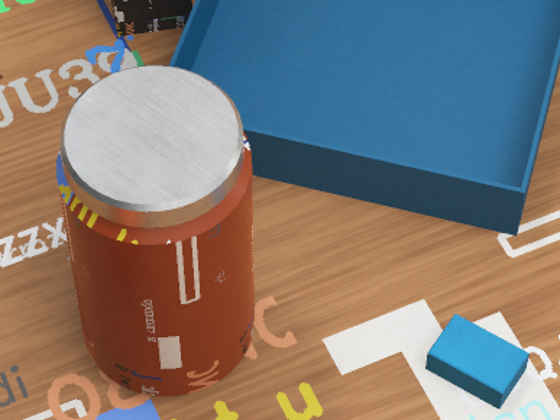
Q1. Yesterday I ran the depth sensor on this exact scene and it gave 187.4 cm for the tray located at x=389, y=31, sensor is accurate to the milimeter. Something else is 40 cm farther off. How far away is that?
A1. 227.4 cm

